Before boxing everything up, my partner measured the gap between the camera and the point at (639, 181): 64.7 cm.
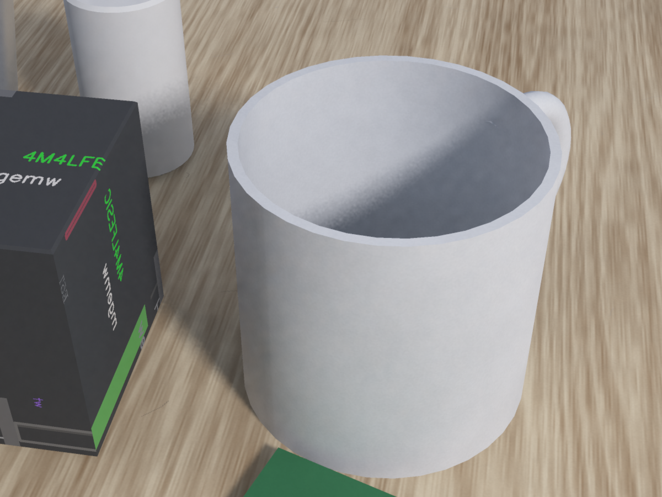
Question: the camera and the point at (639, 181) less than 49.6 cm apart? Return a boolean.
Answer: false

